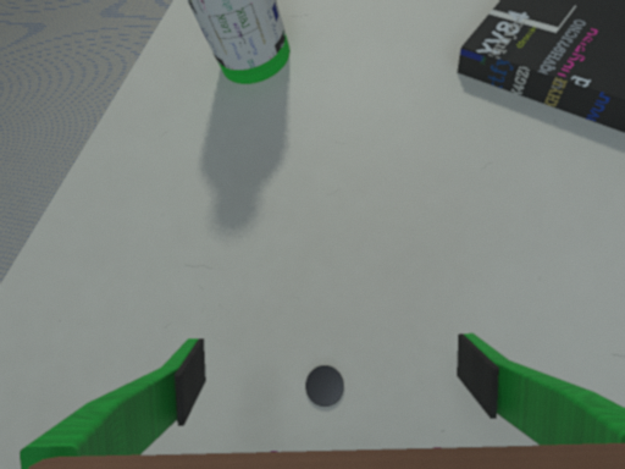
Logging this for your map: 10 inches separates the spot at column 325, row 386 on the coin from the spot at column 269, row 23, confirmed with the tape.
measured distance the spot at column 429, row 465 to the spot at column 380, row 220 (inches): 7
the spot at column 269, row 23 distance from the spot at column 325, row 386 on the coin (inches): 10
